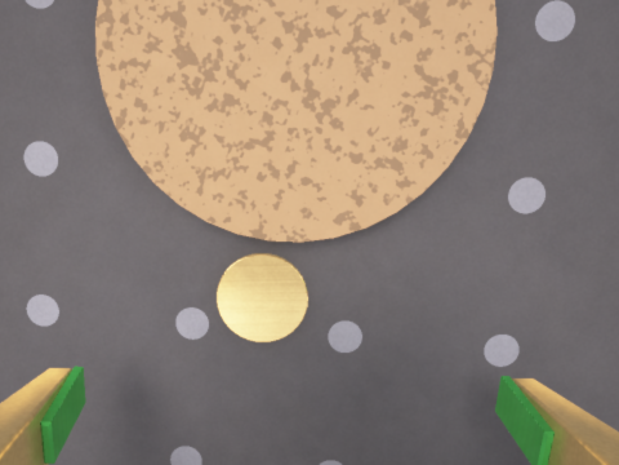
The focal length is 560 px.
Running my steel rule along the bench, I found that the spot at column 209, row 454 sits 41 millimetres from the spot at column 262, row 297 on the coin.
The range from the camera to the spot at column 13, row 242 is 120 millimetres.
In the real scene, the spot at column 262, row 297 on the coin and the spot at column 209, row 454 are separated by 41 millimetres, point to point.
